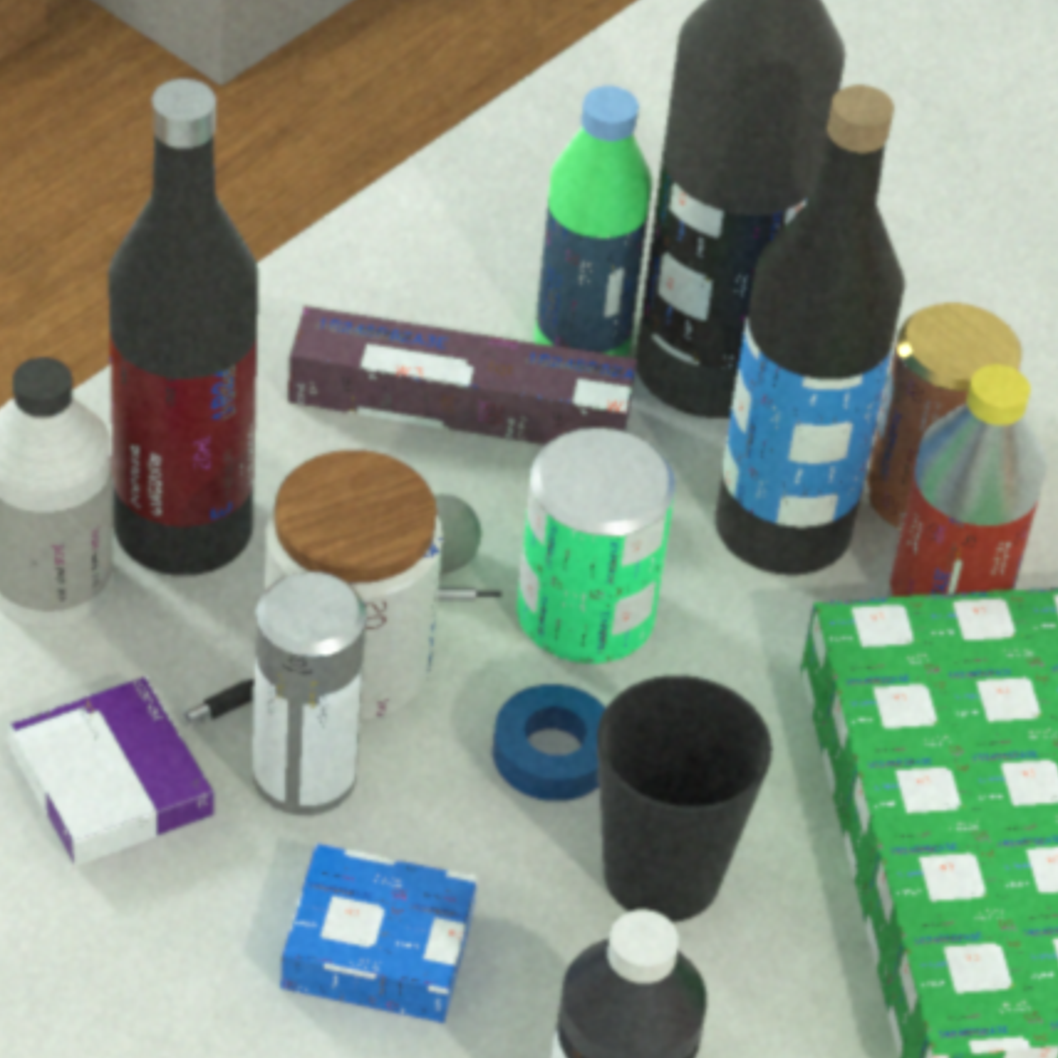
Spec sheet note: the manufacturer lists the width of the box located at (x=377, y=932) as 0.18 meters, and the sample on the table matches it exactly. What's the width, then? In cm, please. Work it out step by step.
Physical size: about 18.0 cm, as given
No estimate is needed, so the answer is 18.0 cm.
